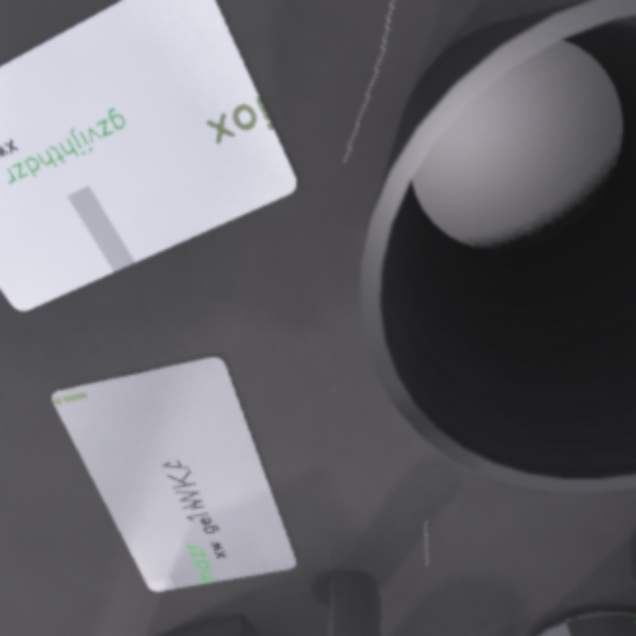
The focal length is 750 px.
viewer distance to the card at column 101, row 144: 187 mm
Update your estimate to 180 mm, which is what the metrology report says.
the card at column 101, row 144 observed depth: 180 mm
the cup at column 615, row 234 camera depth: 171 mm
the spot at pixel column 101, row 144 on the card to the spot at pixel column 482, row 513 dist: 153 mm
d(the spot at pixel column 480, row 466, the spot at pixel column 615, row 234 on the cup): 75 mm
